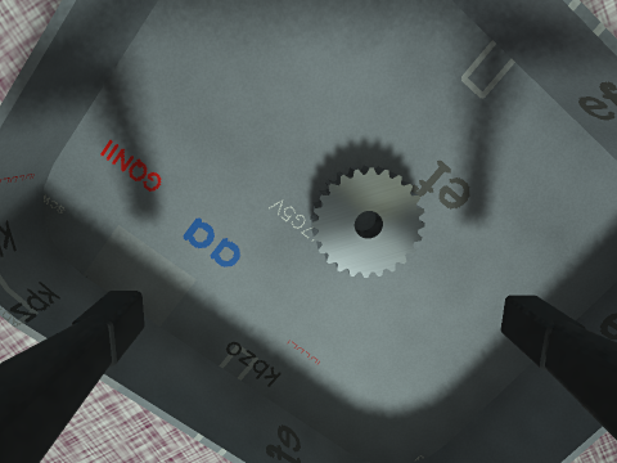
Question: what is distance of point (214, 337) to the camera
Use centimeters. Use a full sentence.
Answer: The camera sees point (214, 337) at a depth of 14.6 cm.

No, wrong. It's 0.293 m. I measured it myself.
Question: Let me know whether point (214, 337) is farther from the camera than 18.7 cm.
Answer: Yep

